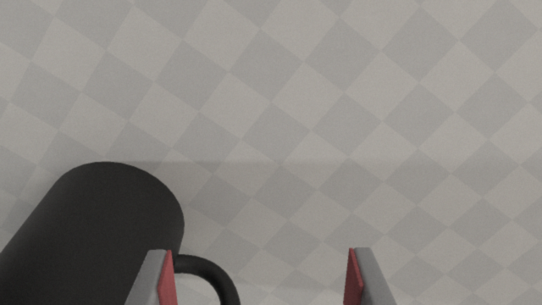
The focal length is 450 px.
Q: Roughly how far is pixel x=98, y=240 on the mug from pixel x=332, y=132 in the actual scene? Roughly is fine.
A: approx. 12 centimetres
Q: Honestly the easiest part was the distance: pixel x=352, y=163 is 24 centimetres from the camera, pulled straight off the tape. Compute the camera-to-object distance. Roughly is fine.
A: 24 centimetres
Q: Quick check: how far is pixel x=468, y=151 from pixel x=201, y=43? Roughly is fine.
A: approx. 15 centimetres
